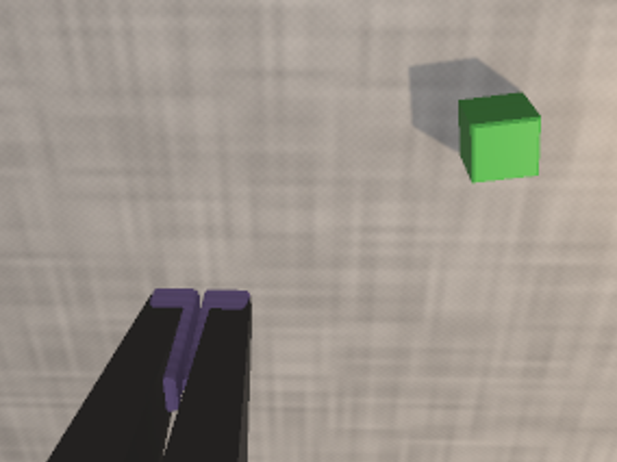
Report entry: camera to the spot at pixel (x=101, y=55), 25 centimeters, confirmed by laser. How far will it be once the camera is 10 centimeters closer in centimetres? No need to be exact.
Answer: 15 centimeters.
